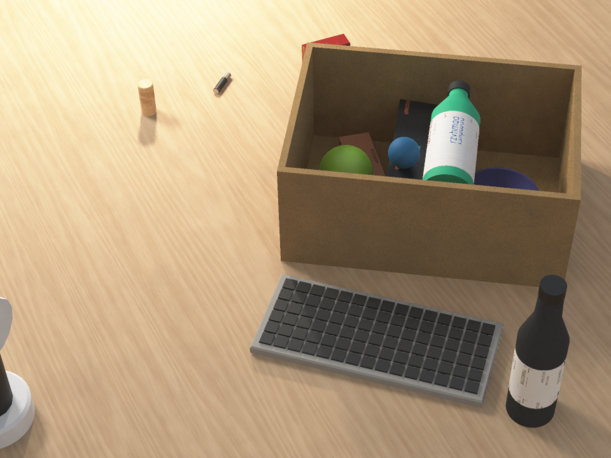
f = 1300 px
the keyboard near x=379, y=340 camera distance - 1.6m
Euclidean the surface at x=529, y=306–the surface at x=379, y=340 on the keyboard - 0.2m
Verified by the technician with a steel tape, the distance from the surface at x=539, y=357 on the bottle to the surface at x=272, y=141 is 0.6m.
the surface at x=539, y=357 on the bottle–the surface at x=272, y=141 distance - 0.6m
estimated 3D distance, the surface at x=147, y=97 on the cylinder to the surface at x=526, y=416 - 0.7m
